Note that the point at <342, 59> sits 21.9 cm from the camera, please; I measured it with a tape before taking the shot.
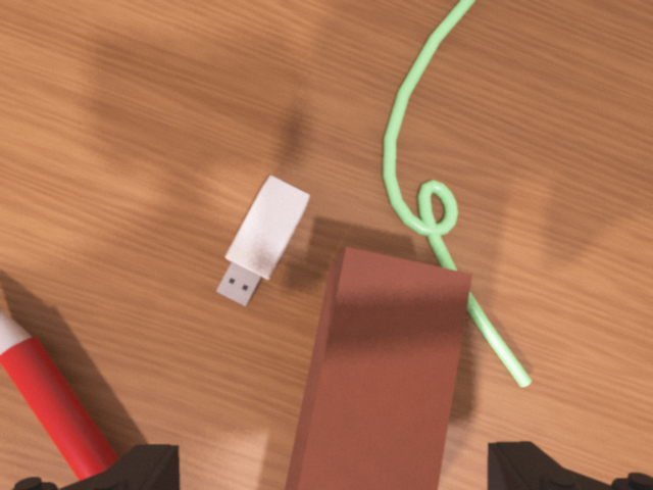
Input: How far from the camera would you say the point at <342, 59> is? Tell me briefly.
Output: The z-distance from the camera to the point at <342, 59> is 21.9 cm.
